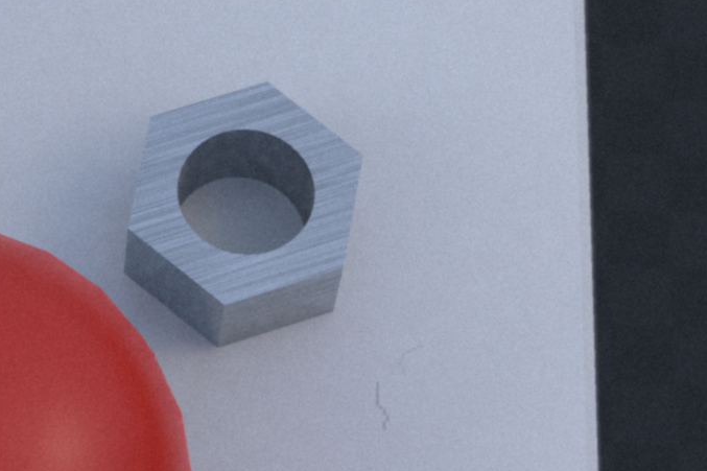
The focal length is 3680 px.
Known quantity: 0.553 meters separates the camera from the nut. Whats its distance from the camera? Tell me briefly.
You said it's 0.553 meters.
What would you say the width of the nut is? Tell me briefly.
0.032 meters
